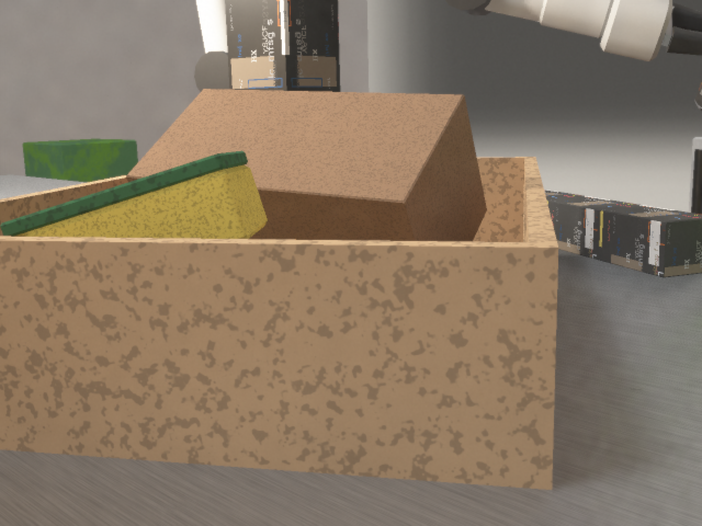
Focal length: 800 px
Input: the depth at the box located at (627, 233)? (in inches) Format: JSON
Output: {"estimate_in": 21.7}
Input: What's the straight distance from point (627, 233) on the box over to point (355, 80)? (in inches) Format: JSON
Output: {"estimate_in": 208.3}
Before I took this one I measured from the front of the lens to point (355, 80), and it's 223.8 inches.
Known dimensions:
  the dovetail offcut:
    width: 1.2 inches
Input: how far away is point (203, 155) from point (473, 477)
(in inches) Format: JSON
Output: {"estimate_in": 10.5}
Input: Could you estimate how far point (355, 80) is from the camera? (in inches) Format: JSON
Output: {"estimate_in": 223.8}
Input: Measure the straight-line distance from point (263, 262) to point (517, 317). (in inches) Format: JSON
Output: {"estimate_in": 3.1}
